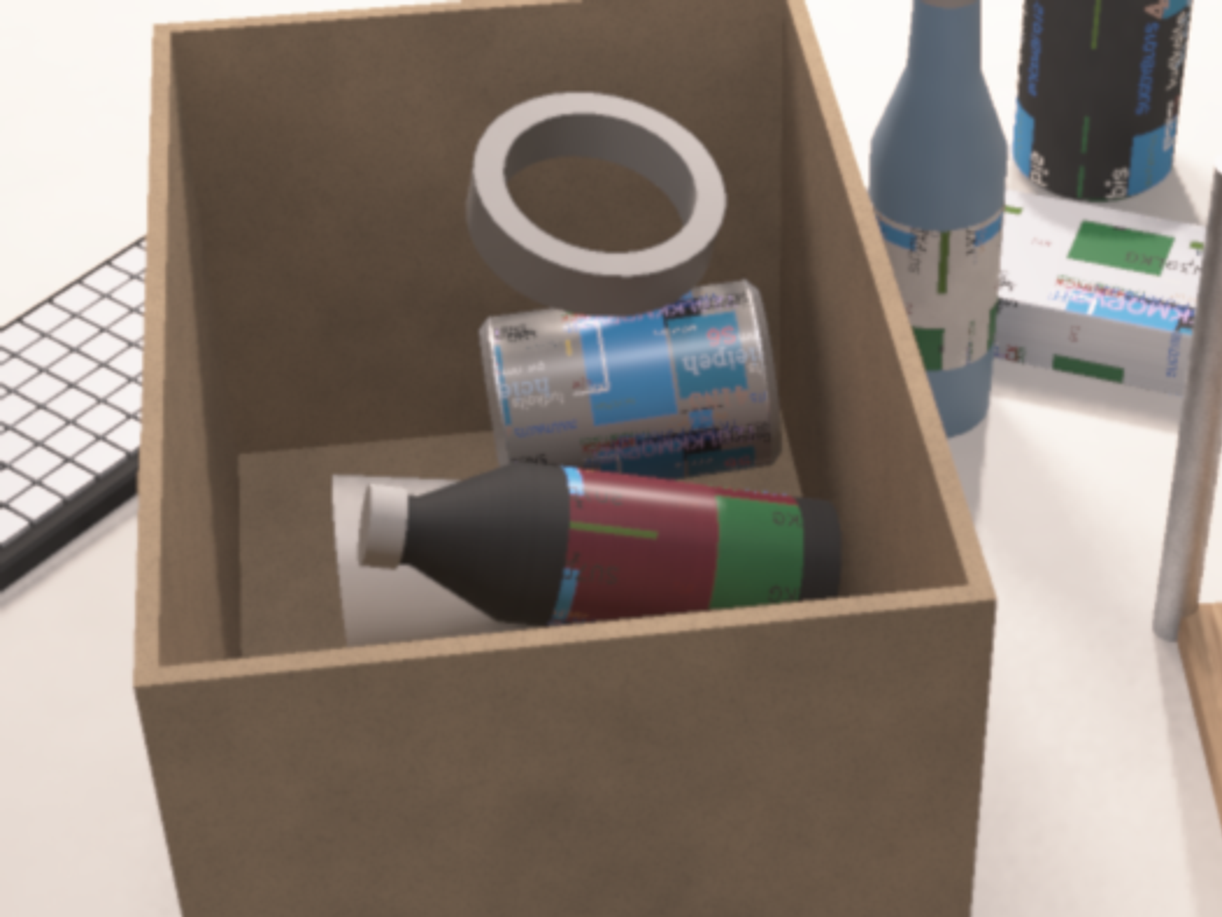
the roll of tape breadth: 95 millimetres
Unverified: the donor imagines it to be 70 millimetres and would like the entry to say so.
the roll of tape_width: 95 millimetres
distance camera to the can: 1035 millimetres
